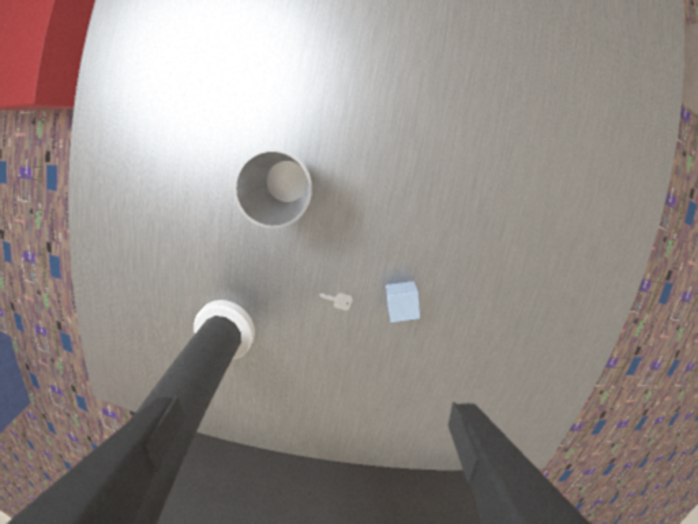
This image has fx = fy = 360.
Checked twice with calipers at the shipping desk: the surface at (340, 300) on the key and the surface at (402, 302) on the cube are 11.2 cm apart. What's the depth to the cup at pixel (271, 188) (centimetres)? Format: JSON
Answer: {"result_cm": 55.2}
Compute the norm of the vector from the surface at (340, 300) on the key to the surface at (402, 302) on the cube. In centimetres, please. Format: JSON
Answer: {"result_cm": 11.2}
